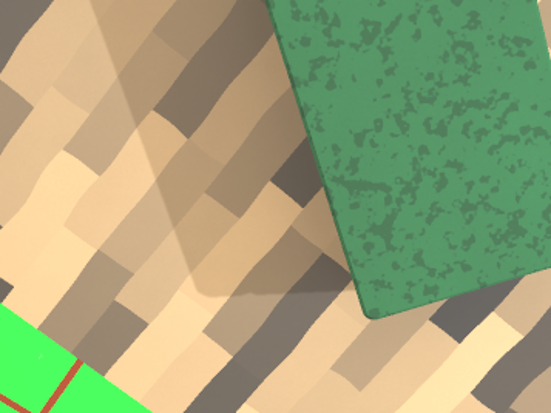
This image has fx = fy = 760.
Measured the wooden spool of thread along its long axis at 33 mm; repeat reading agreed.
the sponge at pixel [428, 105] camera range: 190 mm
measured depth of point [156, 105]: 216 mm
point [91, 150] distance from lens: 219 mm
